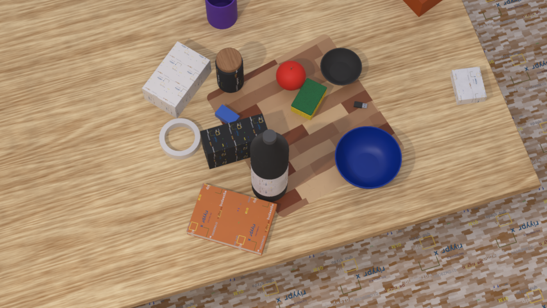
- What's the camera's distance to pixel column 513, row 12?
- I'd estimate 3.67 m.
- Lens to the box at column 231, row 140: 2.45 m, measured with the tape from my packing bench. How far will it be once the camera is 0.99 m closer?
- Going by the figure you gave, it's 1.46 m.
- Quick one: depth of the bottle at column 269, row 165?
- 2.28 m.
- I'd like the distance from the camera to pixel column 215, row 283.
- The camera is 3.3 m from pixel column 215, row 283.
